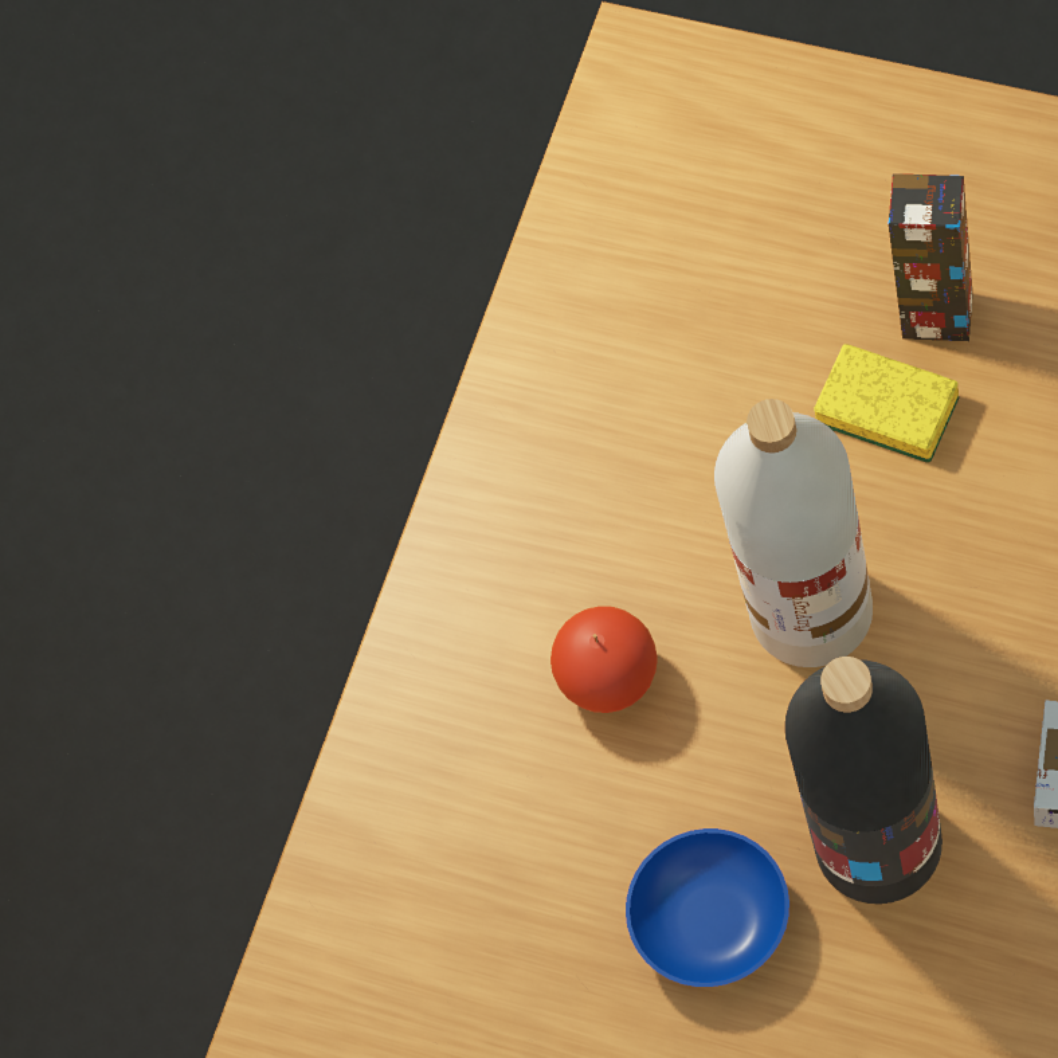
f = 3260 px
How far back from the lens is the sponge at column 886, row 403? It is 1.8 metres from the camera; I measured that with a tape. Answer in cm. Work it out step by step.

Depth = 180.0 cm (given)
Answer: 180.0 cm
